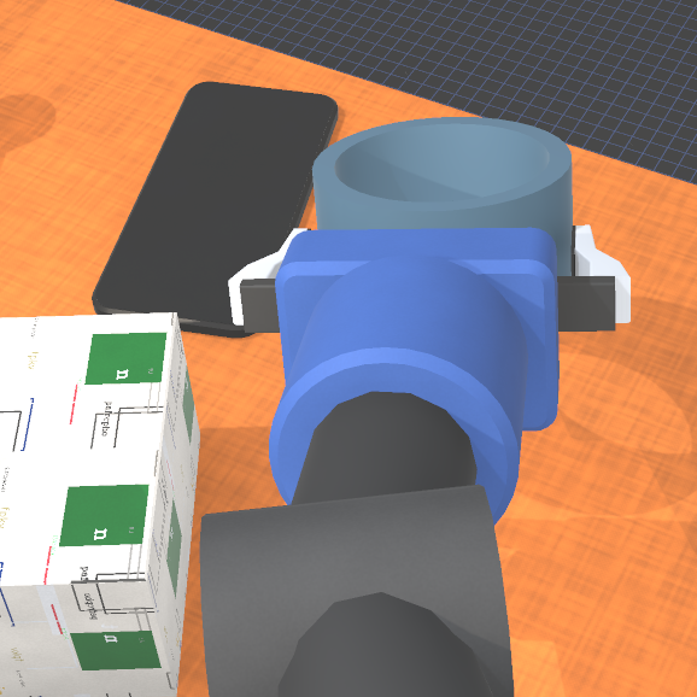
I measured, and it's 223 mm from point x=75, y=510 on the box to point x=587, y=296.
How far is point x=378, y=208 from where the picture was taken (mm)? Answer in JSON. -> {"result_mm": 639}
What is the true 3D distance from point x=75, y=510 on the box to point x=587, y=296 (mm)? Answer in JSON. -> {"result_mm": 223}
